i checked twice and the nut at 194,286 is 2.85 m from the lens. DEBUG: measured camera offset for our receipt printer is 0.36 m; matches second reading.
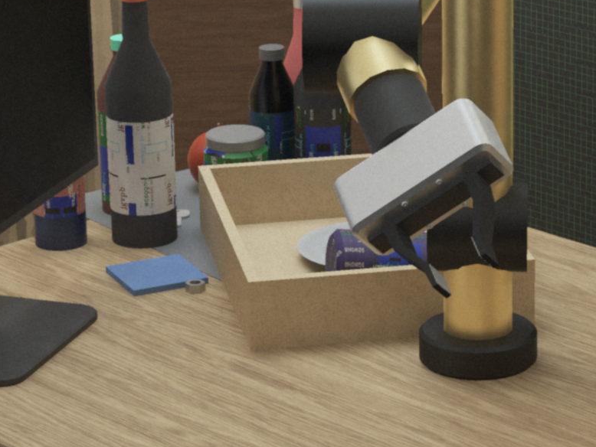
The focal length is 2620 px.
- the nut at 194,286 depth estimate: 2.85 m.
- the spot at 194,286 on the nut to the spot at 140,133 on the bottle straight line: 0.21 m.
